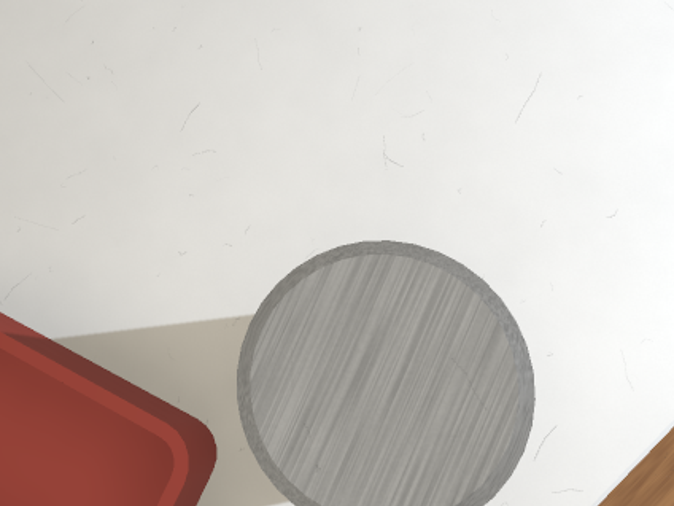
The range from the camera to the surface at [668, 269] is 0.286 m.
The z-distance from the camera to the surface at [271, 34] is 0.315 m.
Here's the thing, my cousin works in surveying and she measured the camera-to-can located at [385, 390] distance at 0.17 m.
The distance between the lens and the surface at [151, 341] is 0.303 m.
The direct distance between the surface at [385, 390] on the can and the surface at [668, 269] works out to 0.168 m.
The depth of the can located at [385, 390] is 0.17 m.
